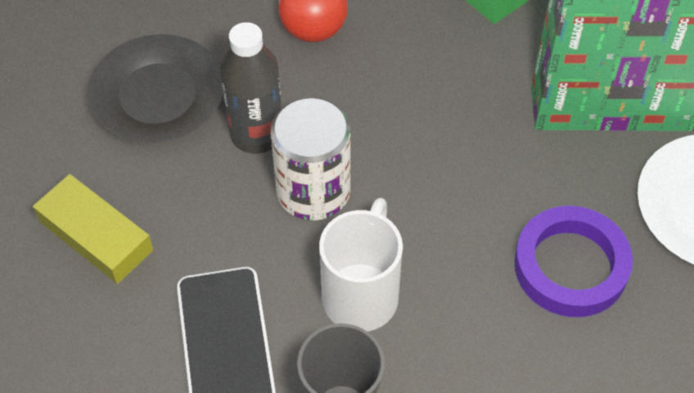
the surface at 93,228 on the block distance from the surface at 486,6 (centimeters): 49.2
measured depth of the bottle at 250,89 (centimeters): 112.7
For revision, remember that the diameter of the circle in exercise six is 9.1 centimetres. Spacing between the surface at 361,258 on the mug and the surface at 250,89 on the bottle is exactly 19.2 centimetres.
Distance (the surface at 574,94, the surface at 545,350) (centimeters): 26.2
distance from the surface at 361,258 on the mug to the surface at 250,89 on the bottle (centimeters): 19.2
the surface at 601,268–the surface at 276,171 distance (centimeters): 32.7
